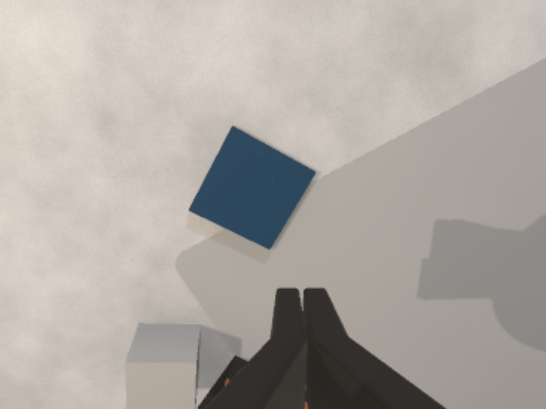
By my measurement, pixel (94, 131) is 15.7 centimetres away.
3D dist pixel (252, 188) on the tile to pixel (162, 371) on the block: 7.9 centimetres.
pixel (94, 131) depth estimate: 15.7 centimetres.
